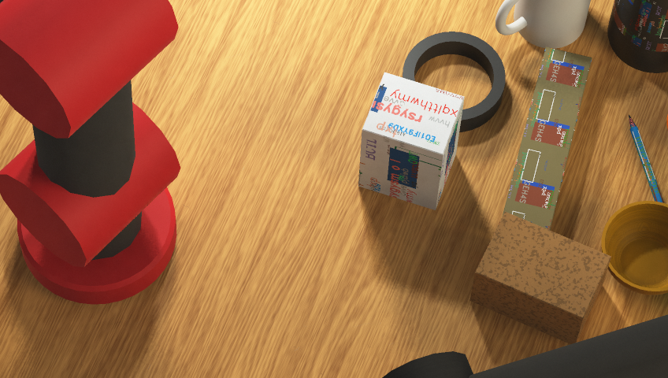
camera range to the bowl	1.96 m
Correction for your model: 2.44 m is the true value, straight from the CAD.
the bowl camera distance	2.44 m
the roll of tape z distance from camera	2.54 m
